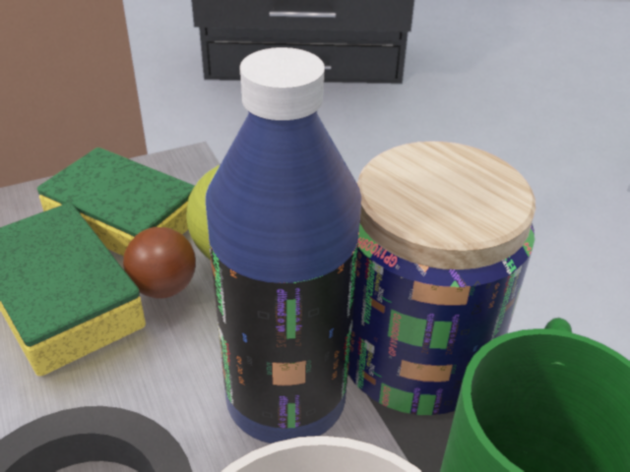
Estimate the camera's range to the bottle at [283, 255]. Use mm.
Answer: 269mm
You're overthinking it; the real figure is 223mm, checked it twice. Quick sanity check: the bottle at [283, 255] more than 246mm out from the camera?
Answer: No
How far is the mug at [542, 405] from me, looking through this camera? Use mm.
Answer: 253mm
